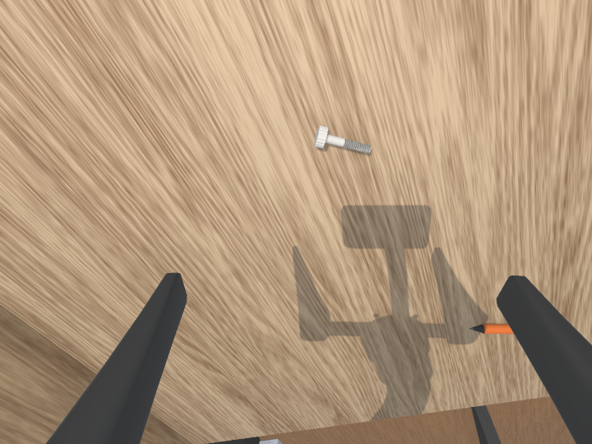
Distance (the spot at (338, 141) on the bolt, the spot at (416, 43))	2.9 inches
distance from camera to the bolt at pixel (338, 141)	9 inches
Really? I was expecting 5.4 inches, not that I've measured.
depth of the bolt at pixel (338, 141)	9 inches
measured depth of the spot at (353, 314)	13.8 inches
